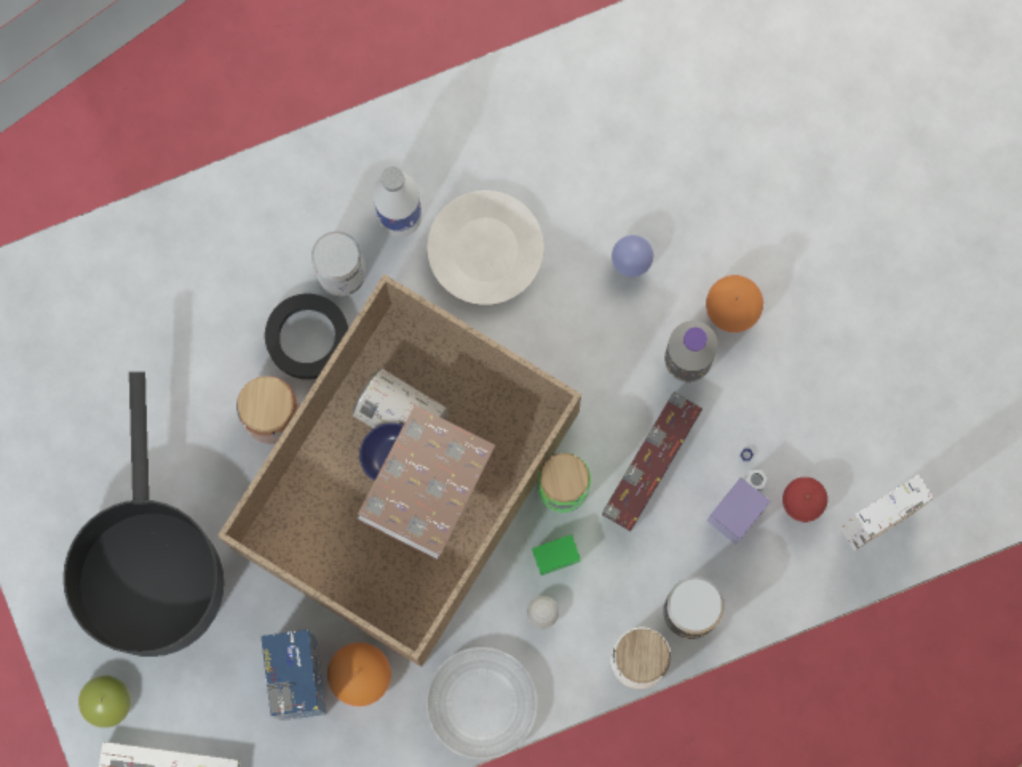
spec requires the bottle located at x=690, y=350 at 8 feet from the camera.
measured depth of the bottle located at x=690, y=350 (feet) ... 12
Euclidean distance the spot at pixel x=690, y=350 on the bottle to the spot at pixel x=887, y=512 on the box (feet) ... 1
